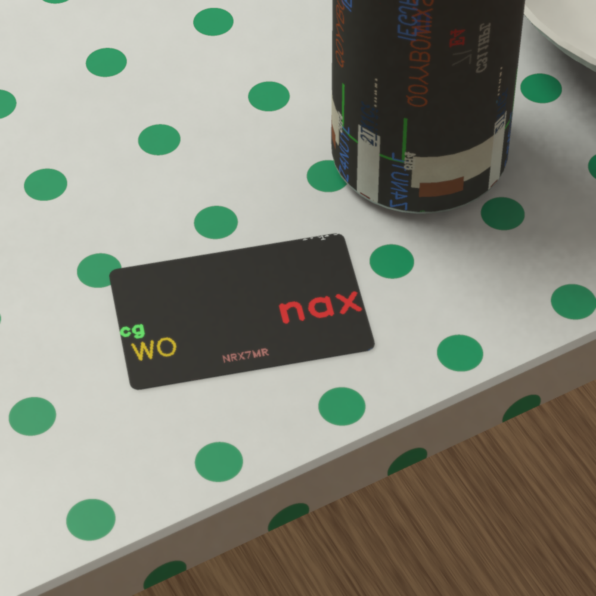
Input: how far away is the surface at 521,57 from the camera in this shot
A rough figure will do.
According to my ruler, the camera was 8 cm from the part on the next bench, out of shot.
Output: Approximately 79 cm
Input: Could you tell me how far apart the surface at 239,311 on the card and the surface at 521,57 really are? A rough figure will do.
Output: Approximately 17 cm
